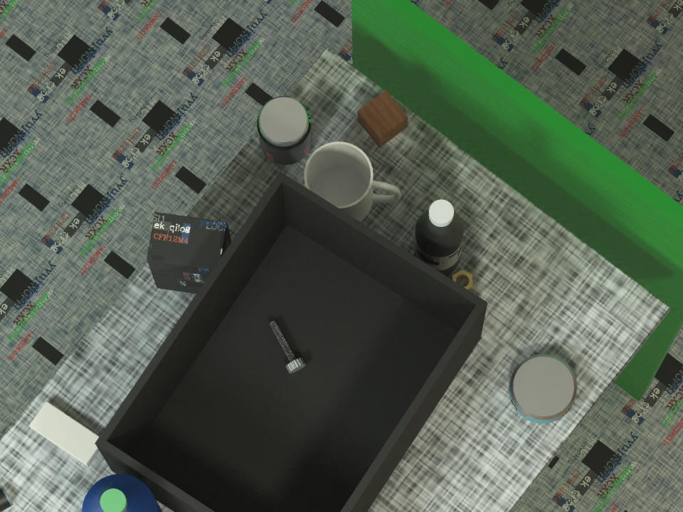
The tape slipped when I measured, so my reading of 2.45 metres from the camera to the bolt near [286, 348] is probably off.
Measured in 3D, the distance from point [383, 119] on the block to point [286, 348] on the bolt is 0.32 metres.
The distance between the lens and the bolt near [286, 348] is 3.51 metres.
